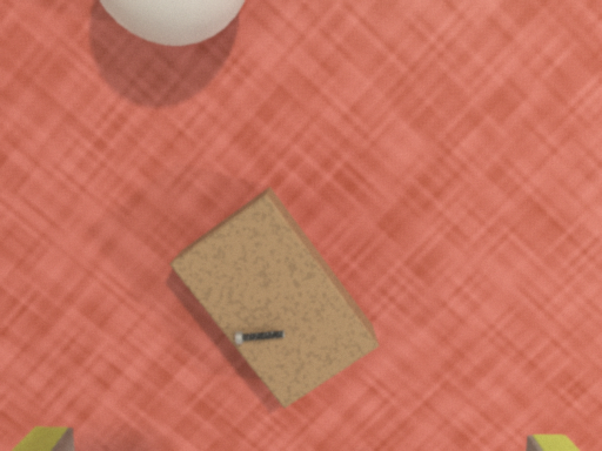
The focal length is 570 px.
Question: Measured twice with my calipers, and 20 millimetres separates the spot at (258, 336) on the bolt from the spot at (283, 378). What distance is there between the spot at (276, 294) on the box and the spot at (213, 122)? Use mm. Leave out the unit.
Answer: 66

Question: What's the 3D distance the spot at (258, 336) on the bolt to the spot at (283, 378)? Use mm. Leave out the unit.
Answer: 20

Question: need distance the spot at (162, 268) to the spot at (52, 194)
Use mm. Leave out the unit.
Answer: 49

